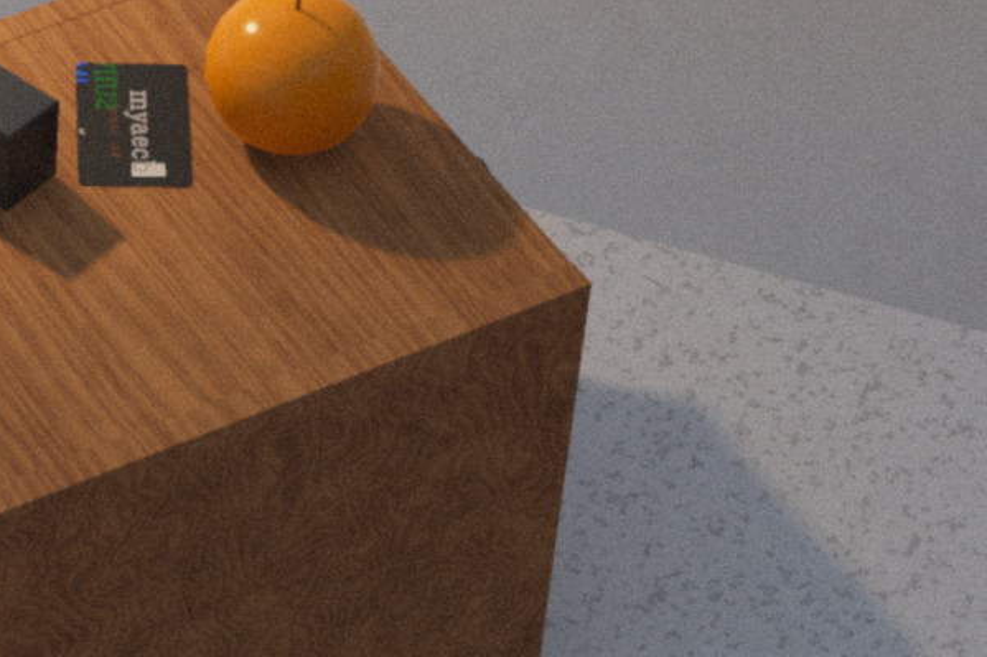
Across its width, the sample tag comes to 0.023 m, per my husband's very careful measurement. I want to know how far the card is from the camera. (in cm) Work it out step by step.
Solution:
Physical size ~ 5.3 cm
Edges: (78, 125), (188, 125)
Apparent size = 188 - 78 = 110 px
Focal length ~ 5320 px
Distance from the camera = focal length * physical size / apparent size = 5320 * 5.3 / 110 = 256.3 cm
